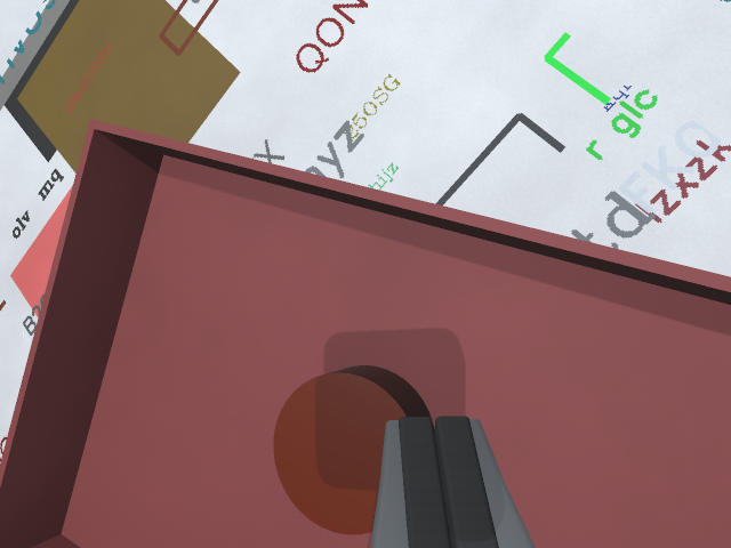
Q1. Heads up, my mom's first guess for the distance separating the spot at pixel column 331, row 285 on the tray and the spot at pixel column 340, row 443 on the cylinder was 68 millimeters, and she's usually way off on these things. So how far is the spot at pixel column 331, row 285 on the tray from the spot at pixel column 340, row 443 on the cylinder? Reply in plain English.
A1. Straight line: 55 millimeters.

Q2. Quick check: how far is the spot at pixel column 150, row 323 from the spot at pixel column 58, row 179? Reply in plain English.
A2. I'd say 90 millimeters.

